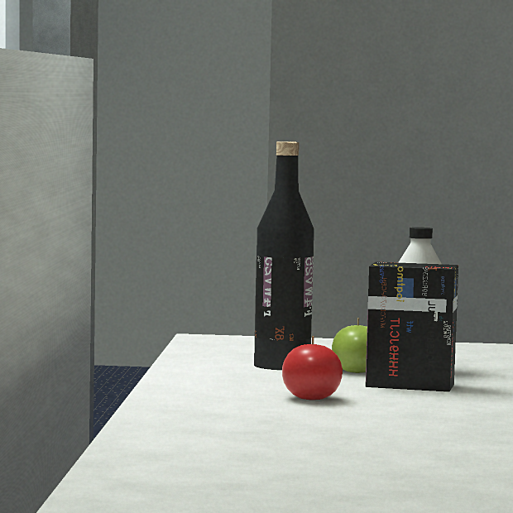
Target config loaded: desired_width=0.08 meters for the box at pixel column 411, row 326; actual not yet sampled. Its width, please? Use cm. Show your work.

Distance ≈ 226.7 cm
Edge pixels: (367, 325), (455, 328)
Size in the image = √((455 - 367)² + (328 - 325)²) = 88 px
Focal length ≈ 1820 px
Actual size = distance · size in the image / focal length = 226.7 · 88 / 1820 = 11.0 cm
